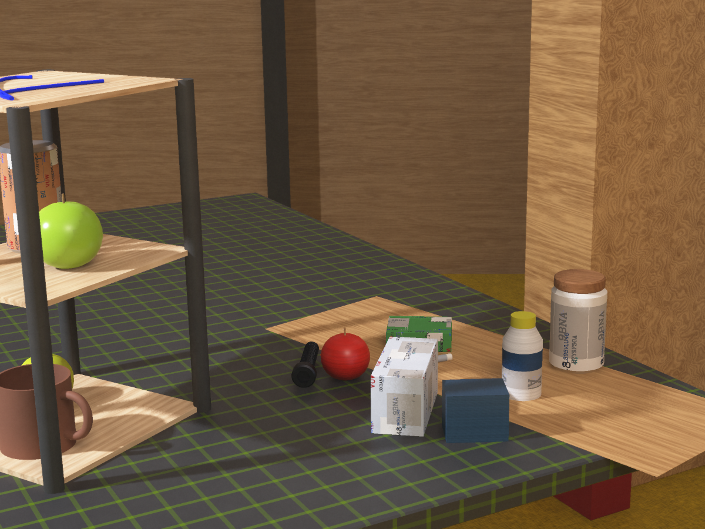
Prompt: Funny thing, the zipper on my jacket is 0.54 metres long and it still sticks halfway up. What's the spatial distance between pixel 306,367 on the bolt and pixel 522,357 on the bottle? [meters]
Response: About 0.27 metres.

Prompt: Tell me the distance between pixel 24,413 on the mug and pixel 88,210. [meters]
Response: About 0.23 metres.

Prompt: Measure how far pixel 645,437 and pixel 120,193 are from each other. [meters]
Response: About 3.73 metres.

